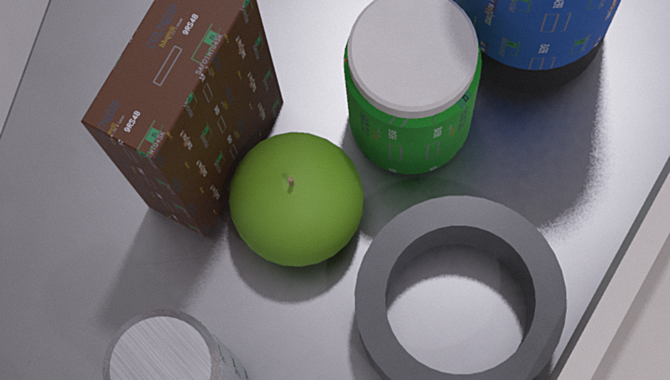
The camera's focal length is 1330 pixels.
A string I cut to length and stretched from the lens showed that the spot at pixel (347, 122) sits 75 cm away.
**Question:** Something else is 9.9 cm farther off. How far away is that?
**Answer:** 84.9 cm

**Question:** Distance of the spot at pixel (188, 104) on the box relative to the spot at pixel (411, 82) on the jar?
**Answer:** 11.2 cm

